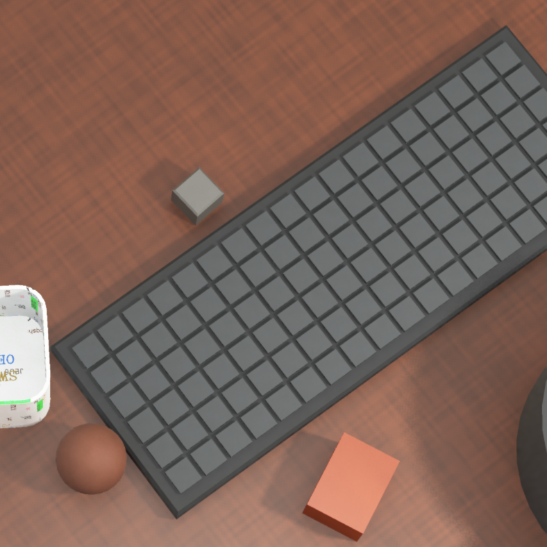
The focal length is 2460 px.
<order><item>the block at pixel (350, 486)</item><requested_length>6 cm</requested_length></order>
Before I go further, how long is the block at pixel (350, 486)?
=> 5 cm.
